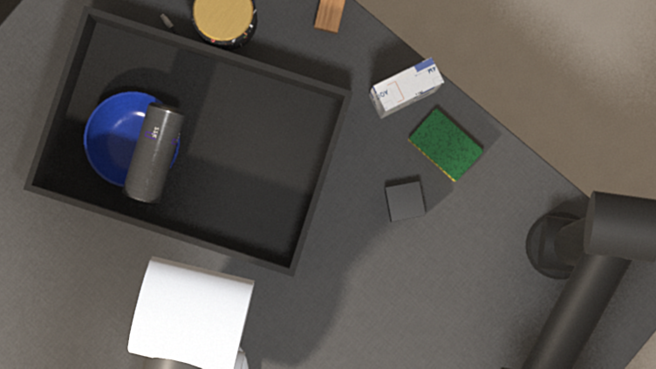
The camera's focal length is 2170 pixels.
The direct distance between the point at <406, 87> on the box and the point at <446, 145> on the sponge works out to 0.18 metres.
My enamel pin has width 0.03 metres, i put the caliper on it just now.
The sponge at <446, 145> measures 0.06 metres across.
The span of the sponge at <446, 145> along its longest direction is 0.09 metres.
